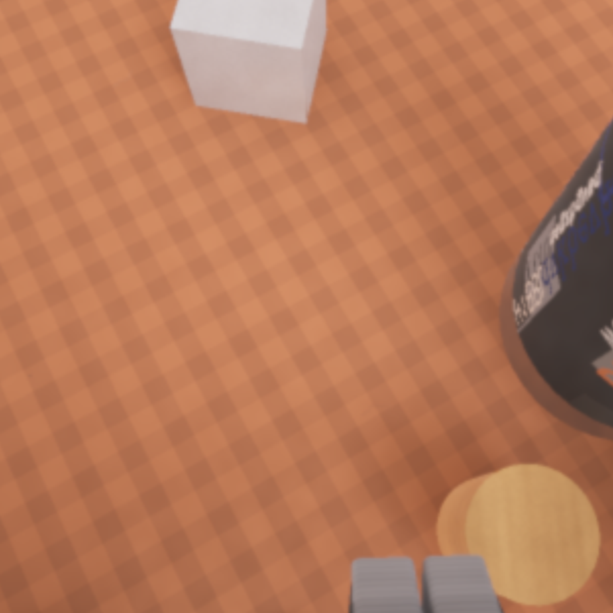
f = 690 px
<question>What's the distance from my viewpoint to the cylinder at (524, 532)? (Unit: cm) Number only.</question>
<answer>13</answer>
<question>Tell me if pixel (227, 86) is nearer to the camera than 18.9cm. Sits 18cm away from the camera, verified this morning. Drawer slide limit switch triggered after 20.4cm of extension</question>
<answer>yes</answer>
